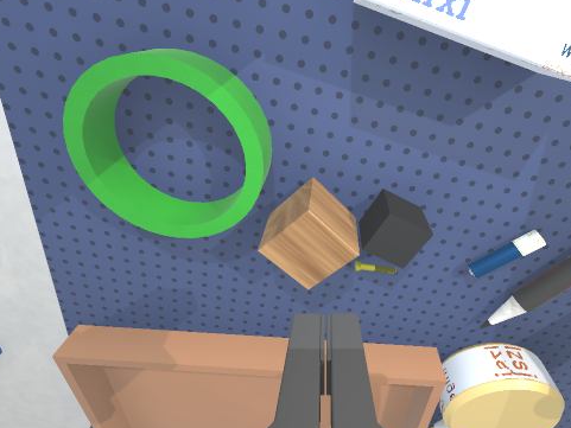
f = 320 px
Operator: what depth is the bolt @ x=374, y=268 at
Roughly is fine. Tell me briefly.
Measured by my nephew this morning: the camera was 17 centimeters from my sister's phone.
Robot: Close to 20 centimeters.
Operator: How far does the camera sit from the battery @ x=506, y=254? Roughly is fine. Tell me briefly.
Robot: Estimated at 18 centimeters.
